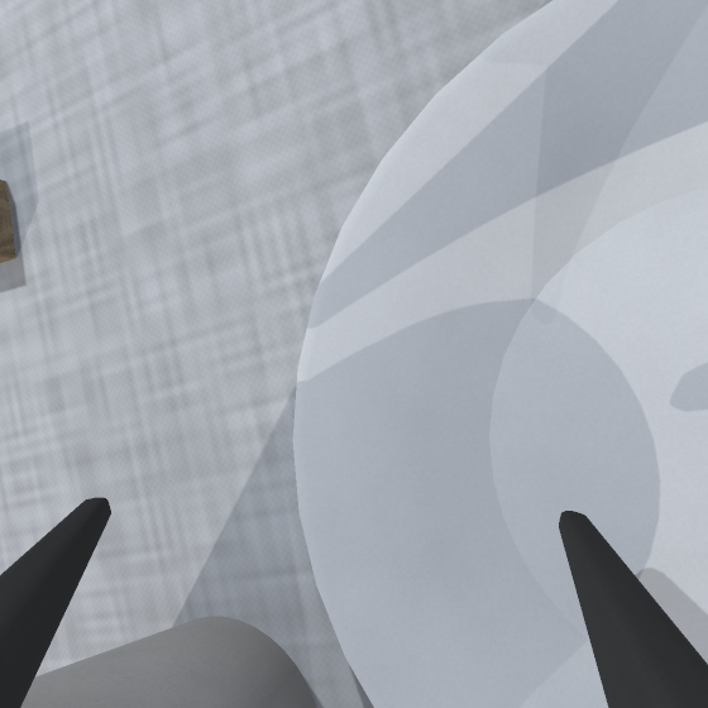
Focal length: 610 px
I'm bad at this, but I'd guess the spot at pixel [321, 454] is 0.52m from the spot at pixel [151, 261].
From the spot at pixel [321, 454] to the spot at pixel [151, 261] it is 0.09m.
